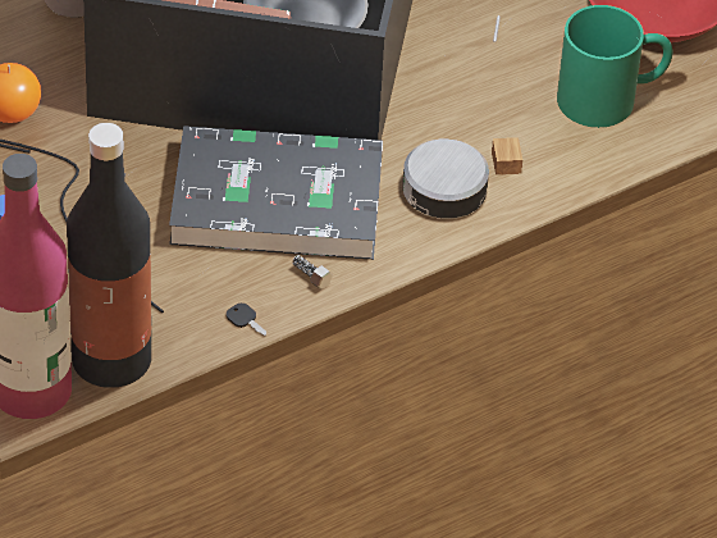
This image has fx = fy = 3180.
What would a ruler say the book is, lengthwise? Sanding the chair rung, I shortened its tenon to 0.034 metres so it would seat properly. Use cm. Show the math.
Depth ≈ 314.1 cm
Endpoints: (176, 185), (378, 200)
Span in pixels = √((378 - 176)² + (200 - 185)²) = 203 px
Physical span = depth × span in pixels / focal length = 314.1 × 203 / 3180 = 20.1 cm
